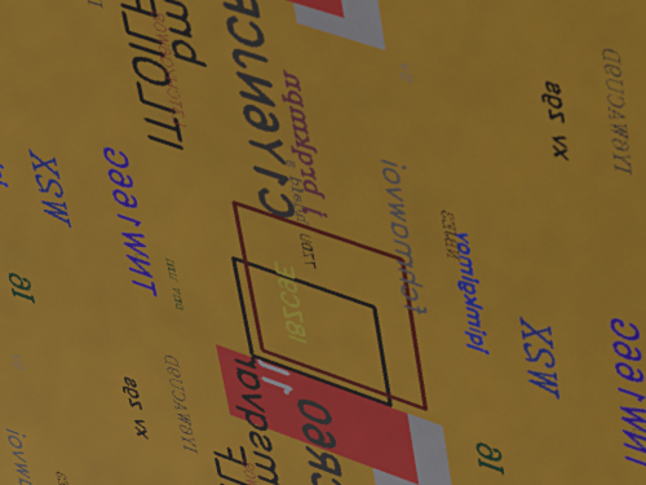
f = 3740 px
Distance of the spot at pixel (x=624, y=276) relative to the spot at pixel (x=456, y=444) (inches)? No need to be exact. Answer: 3 inches
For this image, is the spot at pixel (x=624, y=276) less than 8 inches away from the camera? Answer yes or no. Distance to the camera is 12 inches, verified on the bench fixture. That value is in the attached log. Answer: no
